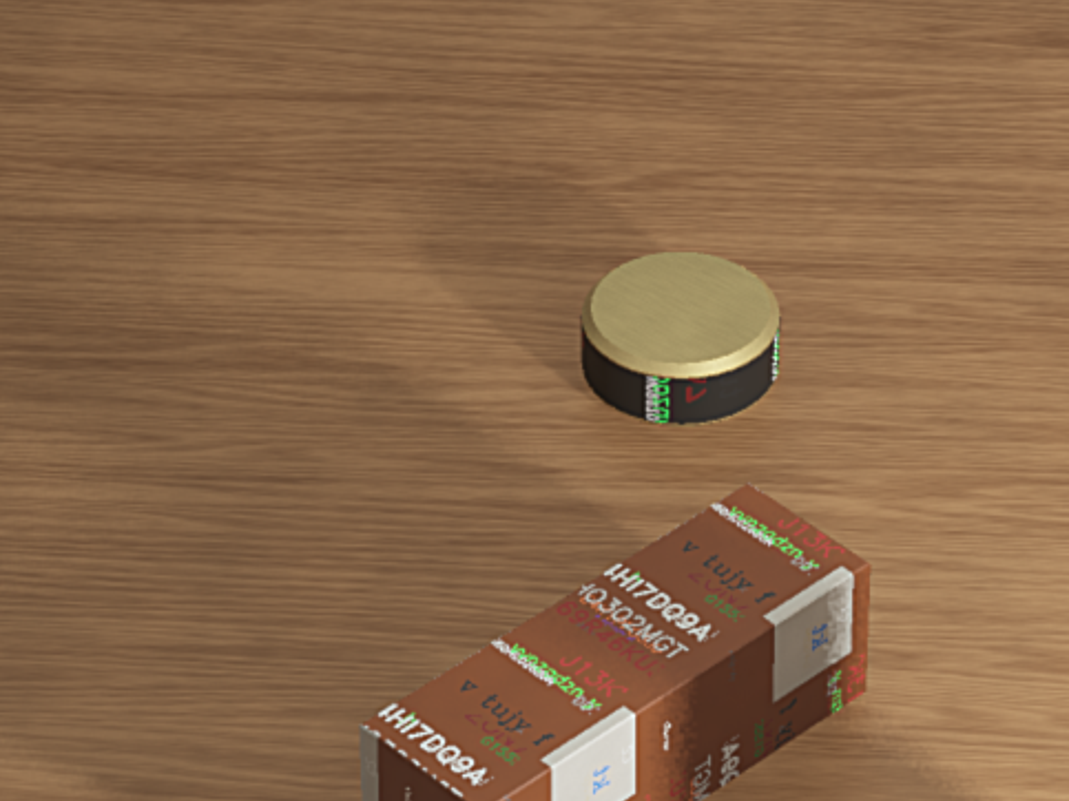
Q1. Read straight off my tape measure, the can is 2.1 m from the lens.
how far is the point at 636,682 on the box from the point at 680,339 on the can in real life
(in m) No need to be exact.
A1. 0.2 m

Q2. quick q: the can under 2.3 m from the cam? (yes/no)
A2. yes

